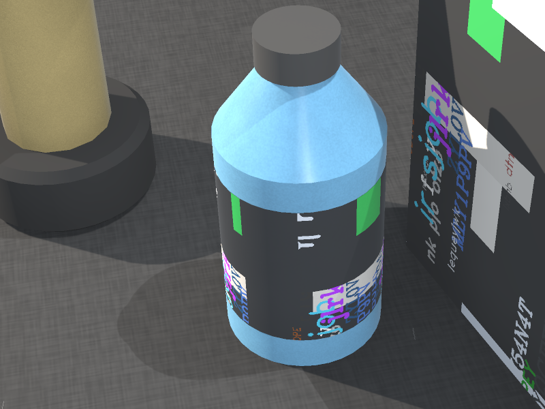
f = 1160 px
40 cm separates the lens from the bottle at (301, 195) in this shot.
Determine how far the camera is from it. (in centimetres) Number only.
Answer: 40
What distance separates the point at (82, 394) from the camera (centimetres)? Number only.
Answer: 45.3
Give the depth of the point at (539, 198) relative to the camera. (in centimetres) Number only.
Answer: 39.2
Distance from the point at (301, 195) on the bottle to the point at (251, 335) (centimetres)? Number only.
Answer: 8.3
